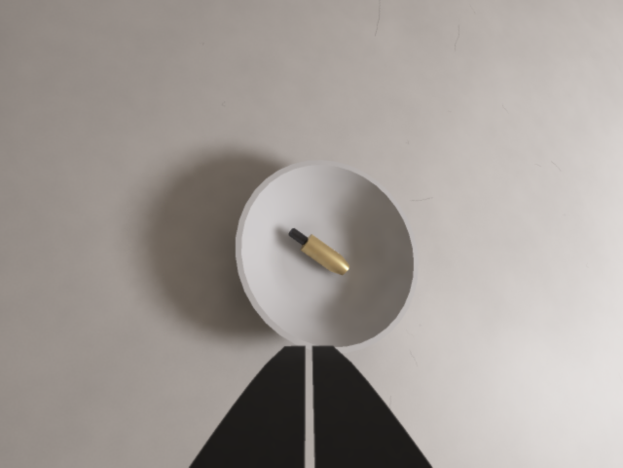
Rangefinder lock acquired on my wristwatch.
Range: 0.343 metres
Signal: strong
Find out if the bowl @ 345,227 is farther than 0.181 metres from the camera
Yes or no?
Yes.
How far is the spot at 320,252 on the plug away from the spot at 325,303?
The distance is about 0.03 metres.
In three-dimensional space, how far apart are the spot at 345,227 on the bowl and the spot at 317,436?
Roughly 0.174 metres in a straight line.
